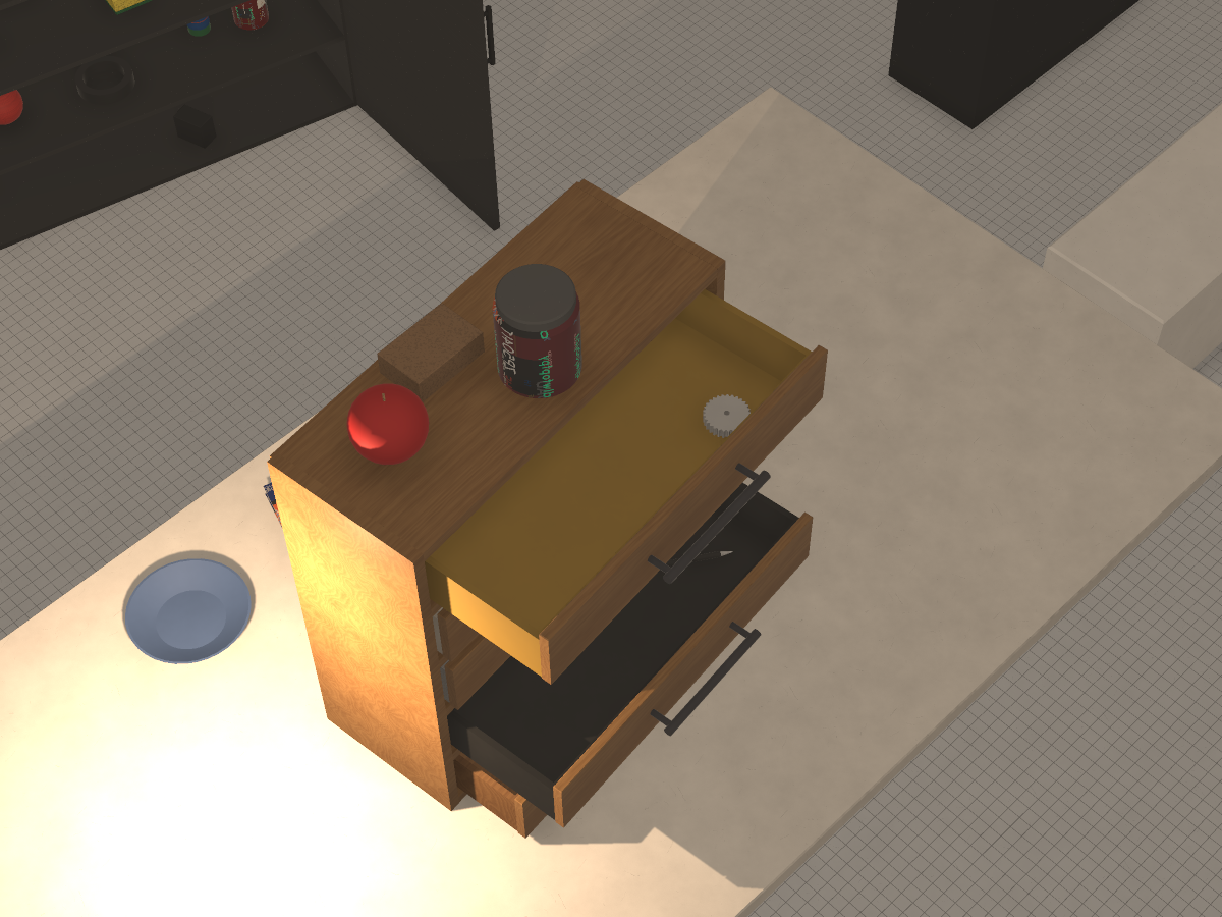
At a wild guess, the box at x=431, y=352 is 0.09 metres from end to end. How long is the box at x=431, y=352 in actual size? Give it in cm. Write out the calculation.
Distance ≈ 219.4 cm
Opposite edges: (394, 382), (468, 322)
Apparent size = √((468 - 394)² + (382 - 322)²) = 95 px
Focal length ≈ 2110 px
Physical size = distance · apparent size / focal length = 219.4 · 95 / 2110 = 9.9 cm
